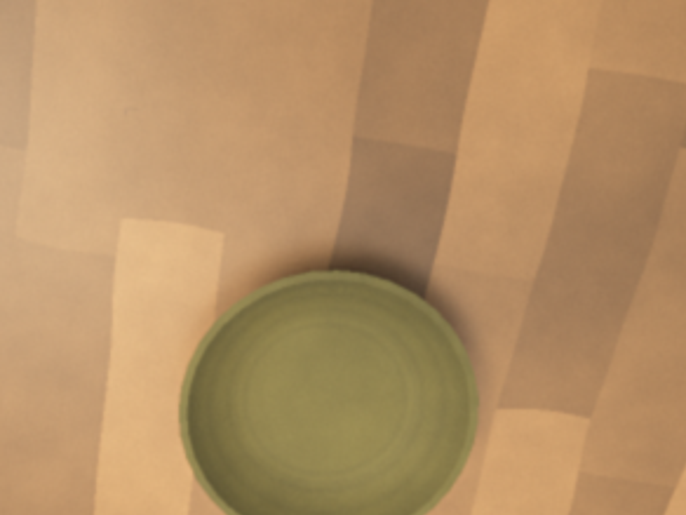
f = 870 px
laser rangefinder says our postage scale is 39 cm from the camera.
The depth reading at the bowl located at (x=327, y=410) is 32 cm.
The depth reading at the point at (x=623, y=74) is 31 cm.
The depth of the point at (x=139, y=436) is 32 cm.
